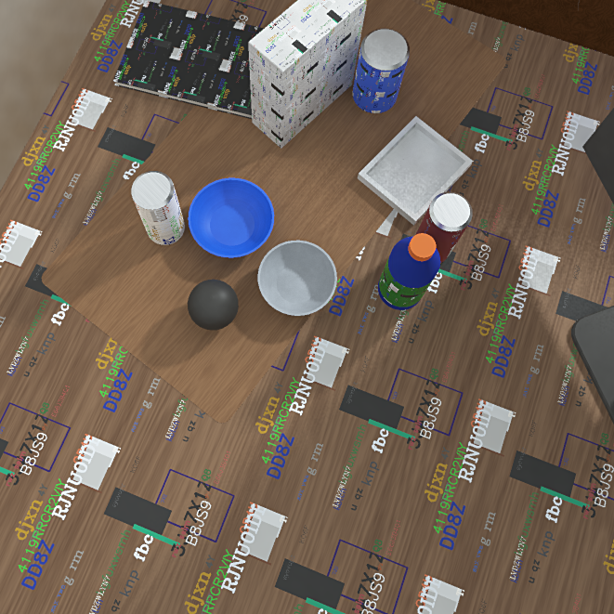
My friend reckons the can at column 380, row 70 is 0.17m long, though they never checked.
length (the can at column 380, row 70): 0.13m
